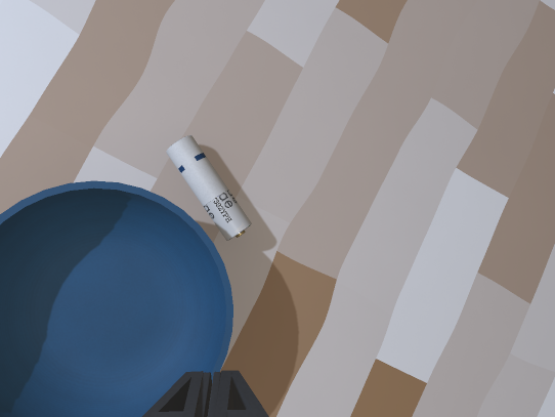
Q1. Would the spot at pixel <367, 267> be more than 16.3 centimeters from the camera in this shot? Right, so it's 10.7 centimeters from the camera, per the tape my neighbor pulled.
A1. No.

